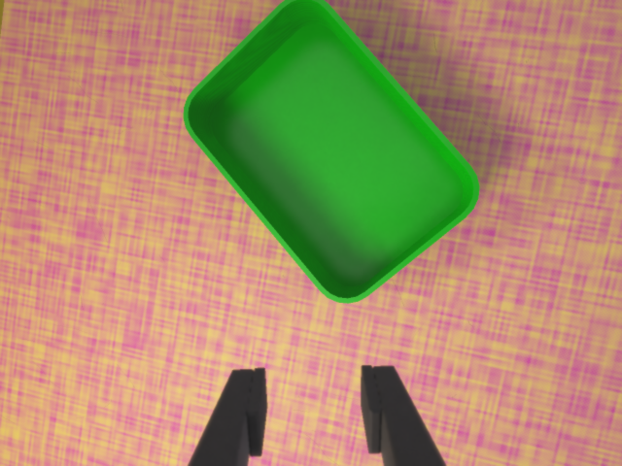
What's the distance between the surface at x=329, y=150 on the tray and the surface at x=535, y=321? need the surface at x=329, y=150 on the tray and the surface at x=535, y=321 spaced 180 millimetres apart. About 206 millimetres.
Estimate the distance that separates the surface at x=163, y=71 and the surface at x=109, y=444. About 338 millimetres.
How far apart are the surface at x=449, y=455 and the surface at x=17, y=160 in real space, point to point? About 454 millimetres.
